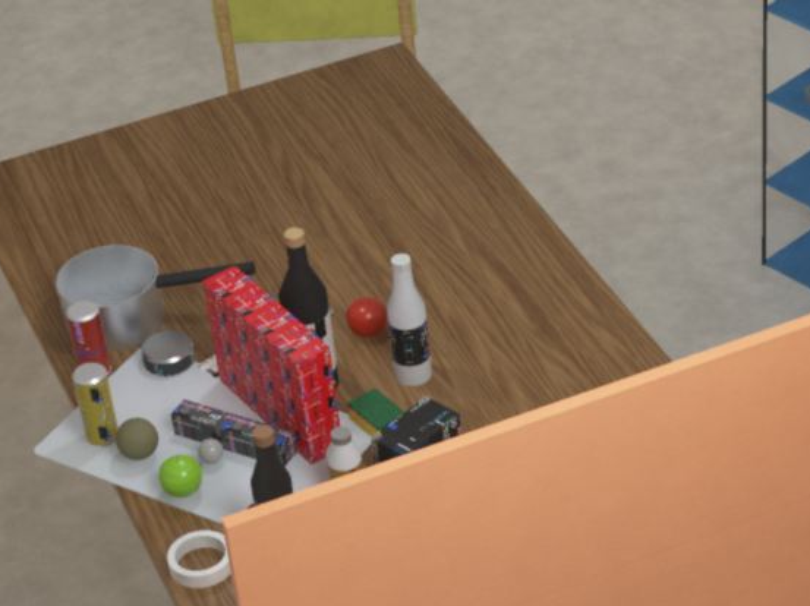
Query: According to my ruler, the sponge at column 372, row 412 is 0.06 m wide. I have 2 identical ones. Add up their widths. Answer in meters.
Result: It works out to 0.12 m.
